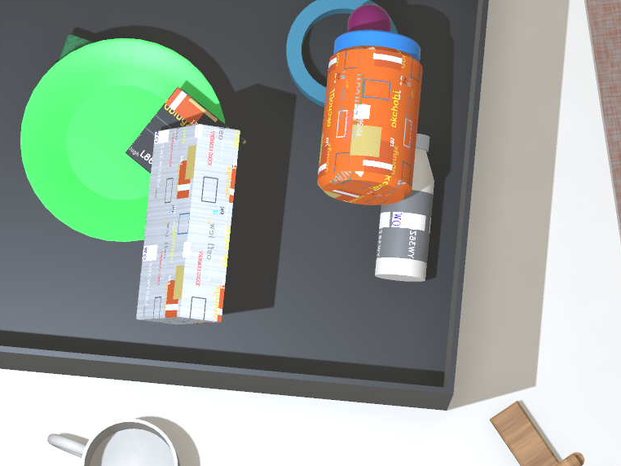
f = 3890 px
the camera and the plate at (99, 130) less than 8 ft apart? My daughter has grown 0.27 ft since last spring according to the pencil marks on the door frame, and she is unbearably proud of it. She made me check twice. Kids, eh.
Nope.

